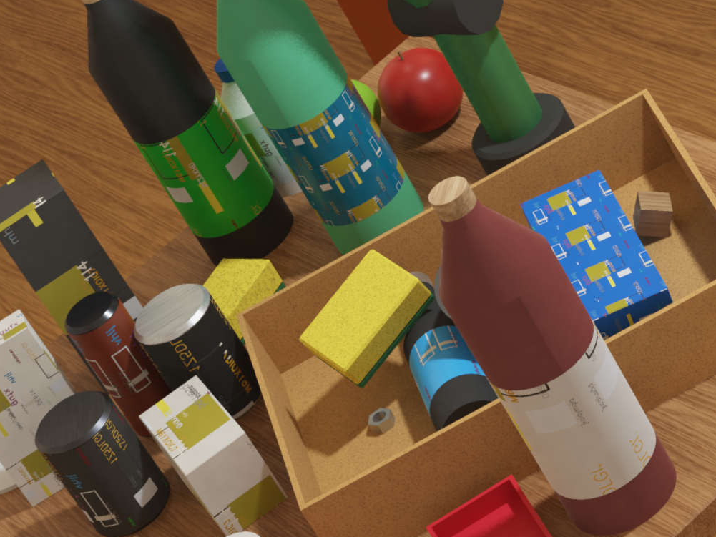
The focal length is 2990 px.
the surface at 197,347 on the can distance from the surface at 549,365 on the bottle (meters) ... 0.48
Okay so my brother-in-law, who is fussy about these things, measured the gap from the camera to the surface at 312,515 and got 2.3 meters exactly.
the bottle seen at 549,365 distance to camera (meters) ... 2.13
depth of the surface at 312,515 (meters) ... 2.3
